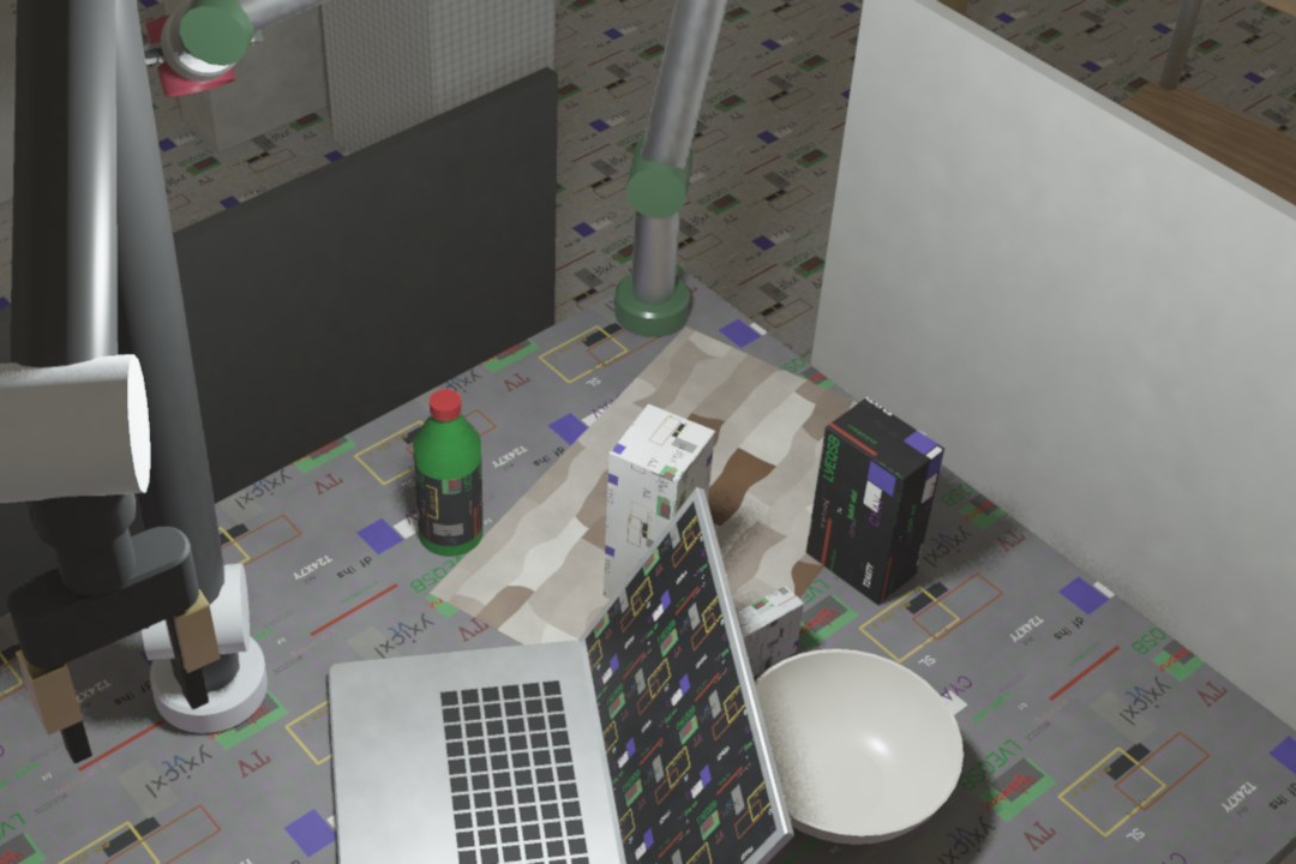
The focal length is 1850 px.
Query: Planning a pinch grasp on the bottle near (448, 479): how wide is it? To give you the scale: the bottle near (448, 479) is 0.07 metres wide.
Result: 0.07 metres.
